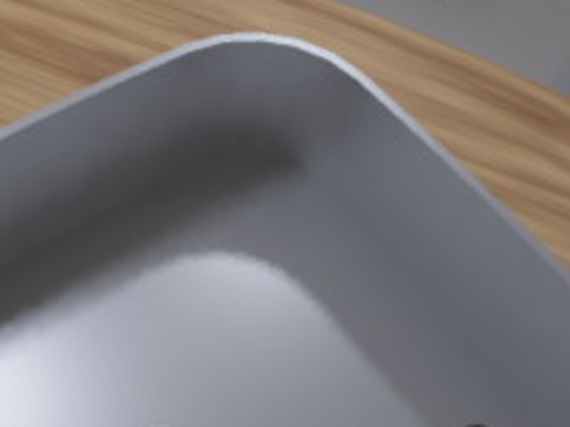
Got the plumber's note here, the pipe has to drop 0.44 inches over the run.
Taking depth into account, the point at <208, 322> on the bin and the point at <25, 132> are 4 inches apart.
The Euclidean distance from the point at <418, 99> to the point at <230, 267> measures 5 inches.
